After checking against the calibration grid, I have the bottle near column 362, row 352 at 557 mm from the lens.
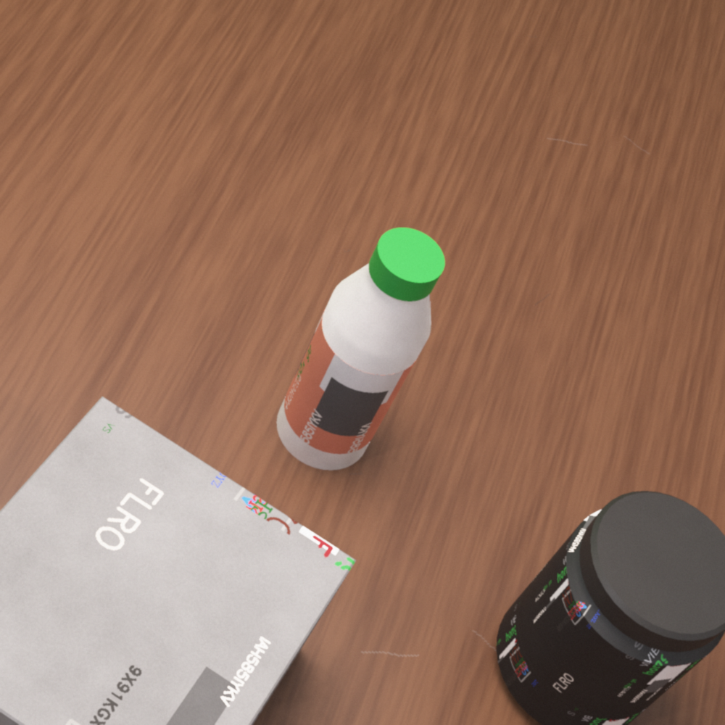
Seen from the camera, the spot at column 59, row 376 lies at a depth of 609 mm.
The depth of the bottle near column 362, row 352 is 557 mm.
